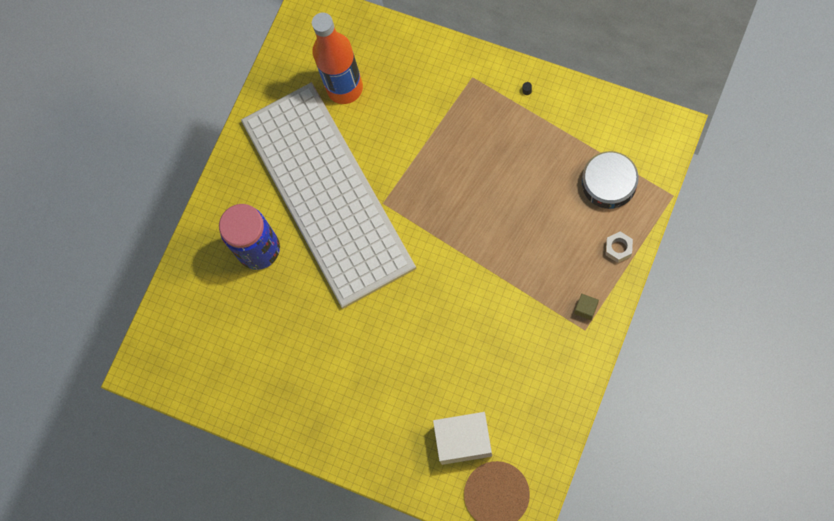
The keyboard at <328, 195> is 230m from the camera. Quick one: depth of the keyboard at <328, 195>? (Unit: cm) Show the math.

230m can't be right, so I'll go by the picture.
Actual span ≈ 12.8 cm
Edge pixels: (292, 213), (364, 175)
Span in the image = √((364 - 292)² + (213 - 175)²) = 81 px
Focal length ≈ 1220 px
Distance from the camera = focal length · actual span / span in the image = 1220 · 12.8 / 81 = 192.8 cm
